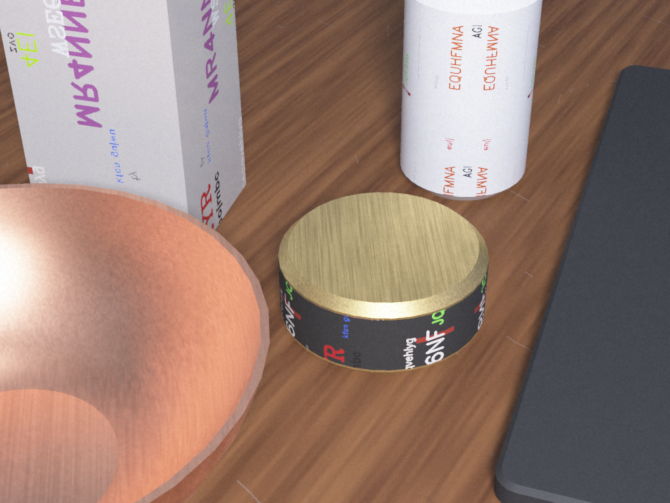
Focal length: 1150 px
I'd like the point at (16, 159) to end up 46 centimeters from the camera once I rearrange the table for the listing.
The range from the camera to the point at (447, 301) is 43.6 centimeters.
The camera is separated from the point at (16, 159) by 58.7 centimeters.
